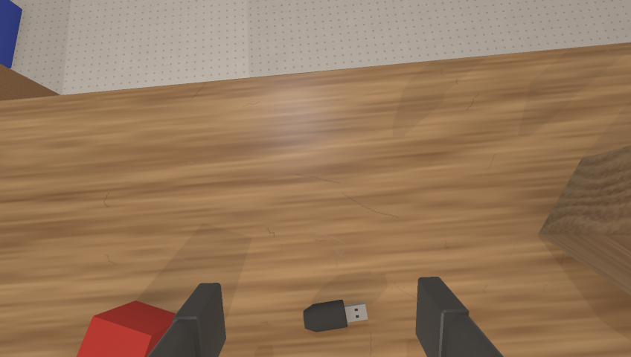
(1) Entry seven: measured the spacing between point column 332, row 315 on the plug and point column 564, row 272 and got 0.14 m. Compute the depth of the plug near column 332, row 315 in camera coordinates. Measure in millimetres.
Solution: 139 millimetres
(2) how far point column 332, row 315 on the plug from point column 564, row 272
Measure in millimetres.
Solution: 140 millimetres
